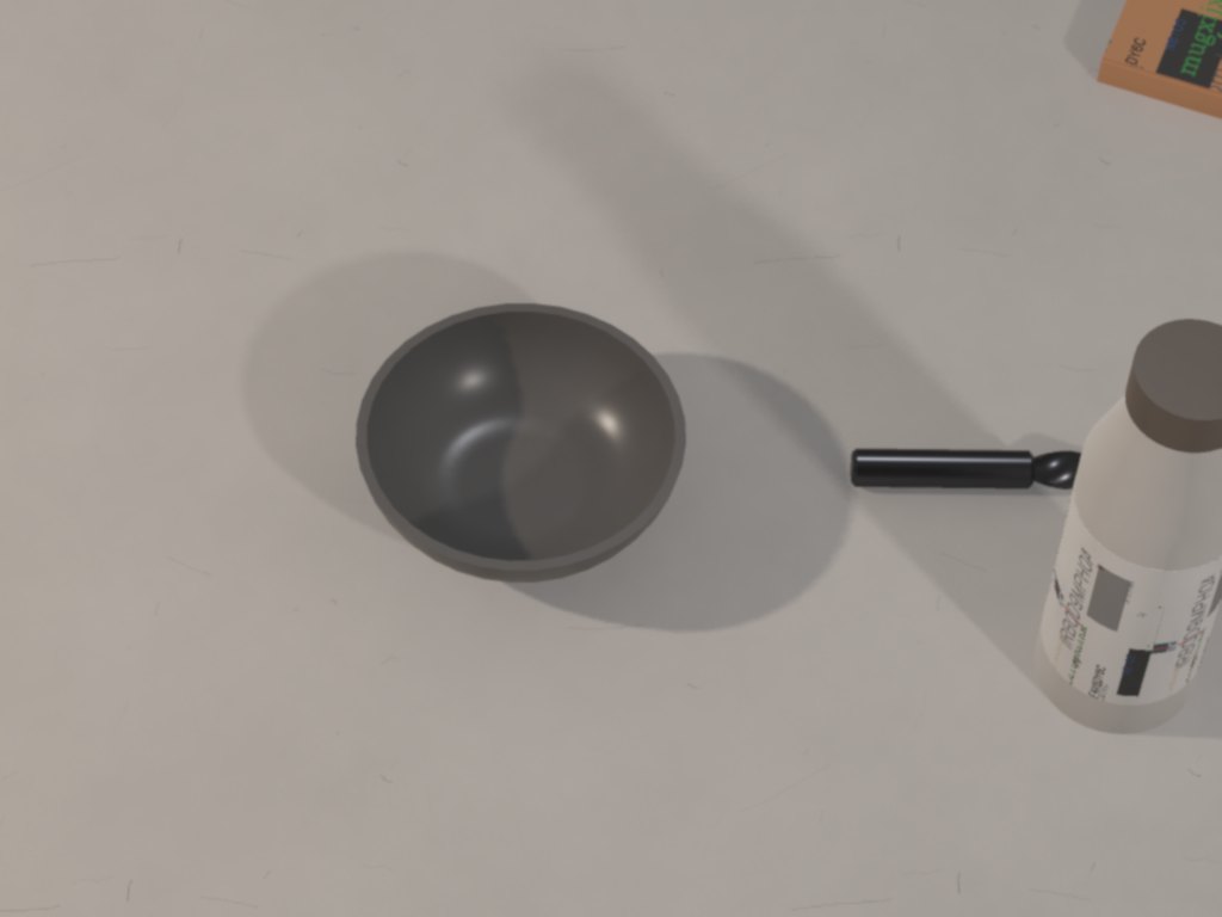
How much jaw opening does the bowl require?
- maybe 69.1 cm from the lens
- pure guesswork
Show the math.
Depth ≈ 84.7 cm
Opposite edges: (356, 442), (685, 442)
Span in pixels = 685 - 356 = 329 px
Focal length ≈ 3130 px
True span = depth * span in pixels / focal length = 84.7 * 329 / 3130 = 8.9 cm
